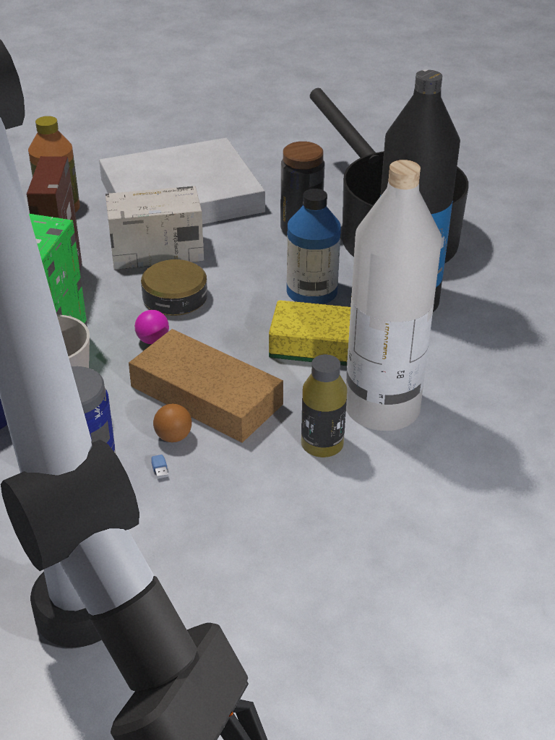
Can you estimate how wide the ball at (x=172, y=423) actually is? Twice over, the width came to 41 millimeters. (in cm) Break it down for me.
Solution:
Real span ≈ 4.1 cm (given)
So the width is 4.1 cm.
